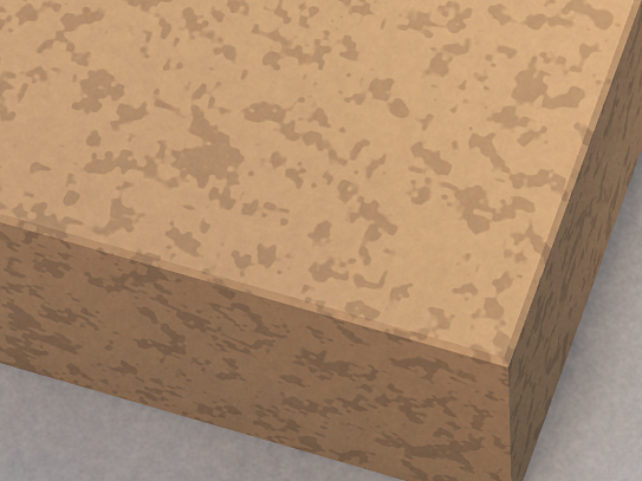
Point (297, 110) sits 0.77 m from the camera.
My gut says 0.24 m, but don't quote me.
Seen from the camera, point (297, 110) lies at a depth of 0.77 m.
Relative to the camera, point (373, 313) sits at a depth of 0.76 m.
